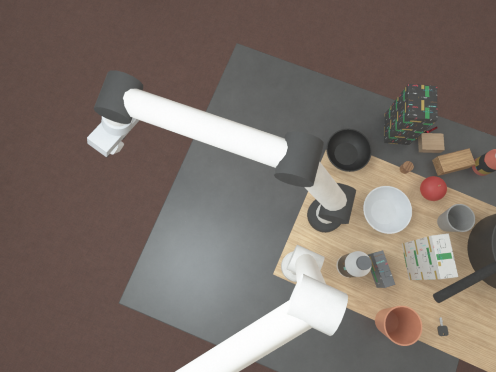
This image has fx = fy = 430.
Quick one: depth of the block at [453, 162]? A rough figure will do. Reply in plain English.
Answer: Roughly 42 inches from the viewpoint.
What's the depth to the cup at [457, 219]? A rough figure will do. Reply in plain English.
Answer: Maybe 42 inches.
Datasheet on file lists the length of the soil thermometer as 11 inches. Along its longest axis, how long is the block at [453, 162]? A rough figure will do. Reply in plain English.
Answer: It comes to about 4 inches.
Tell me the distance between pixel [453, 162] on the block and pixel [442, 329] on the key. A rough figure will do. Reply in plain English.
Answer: The distance is about 16 inches.
